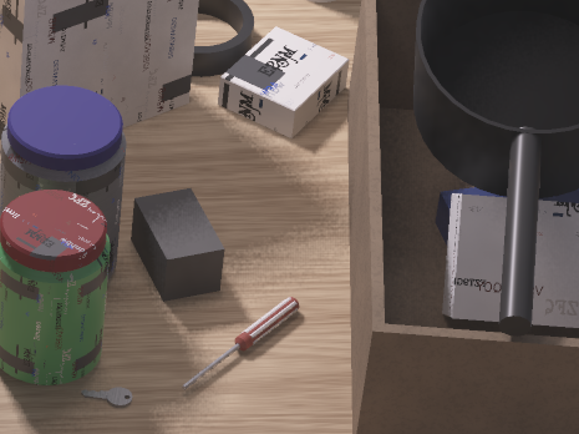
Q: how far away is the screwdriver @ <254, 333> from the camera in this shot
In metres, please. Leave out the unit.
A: 2.25
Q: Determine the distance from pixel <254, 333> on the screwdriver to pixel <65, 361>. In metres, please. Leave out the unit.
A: 0.15
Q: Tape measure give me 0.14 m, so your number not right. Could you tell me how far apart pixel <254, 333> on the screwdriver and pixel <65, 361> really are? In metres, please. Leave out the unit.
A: 0.14
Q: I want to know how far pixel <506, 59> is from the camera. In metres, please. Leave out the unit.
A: 2.21
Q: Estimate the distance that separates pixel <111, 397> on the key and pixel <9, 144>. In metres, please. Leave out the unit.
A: 0.18
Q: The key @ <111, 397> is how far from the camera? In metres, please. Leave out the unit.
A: 2.08
